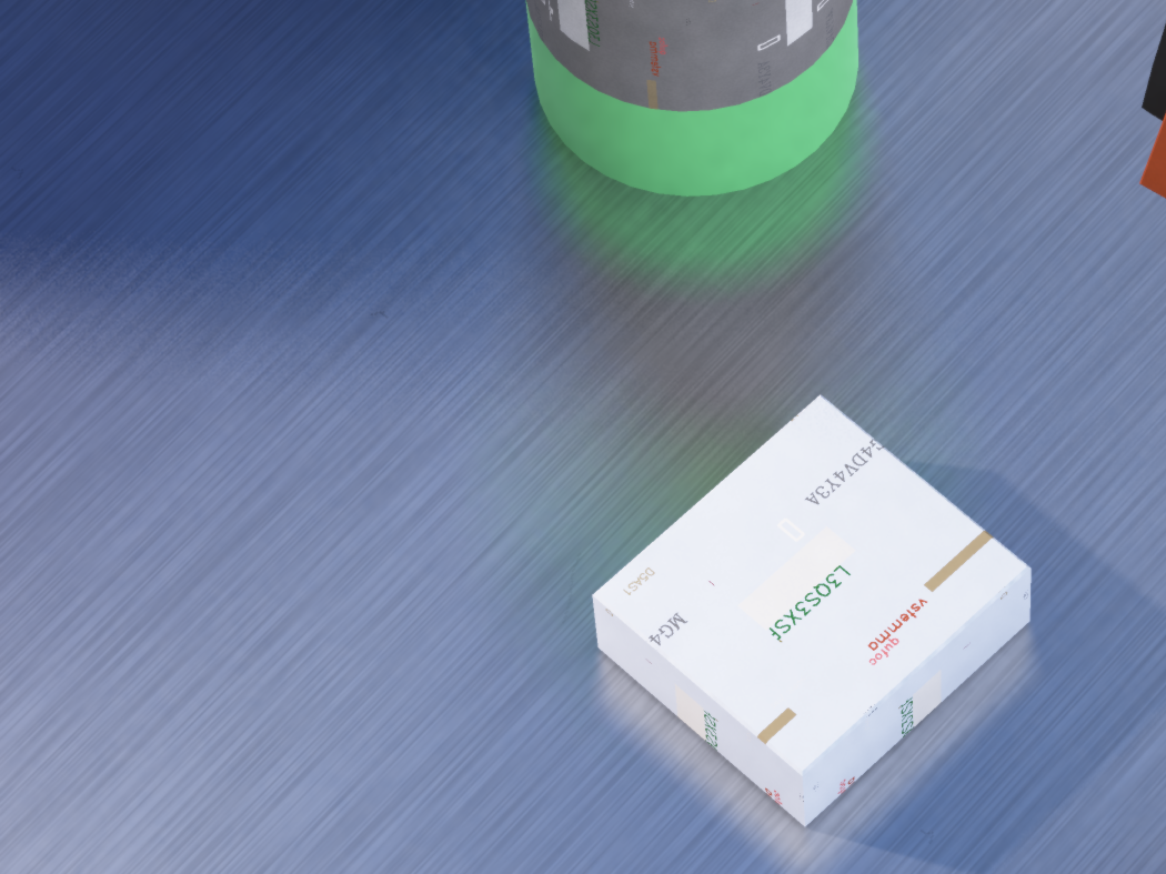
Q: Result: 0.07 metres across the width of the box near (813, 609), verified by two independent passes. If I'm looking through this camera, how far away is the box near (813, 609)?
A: Depth: 1.15 metres.
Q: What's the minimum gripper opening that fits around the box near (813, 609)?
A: 0.07 metres wide.
